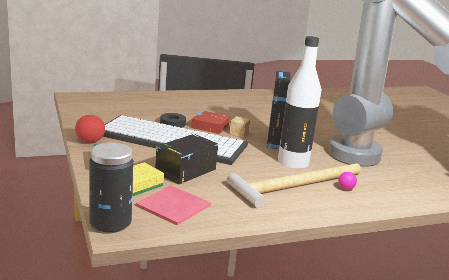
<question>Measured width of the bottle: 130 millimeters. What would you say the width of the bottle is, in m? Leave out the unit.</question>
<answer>0.13</answer>
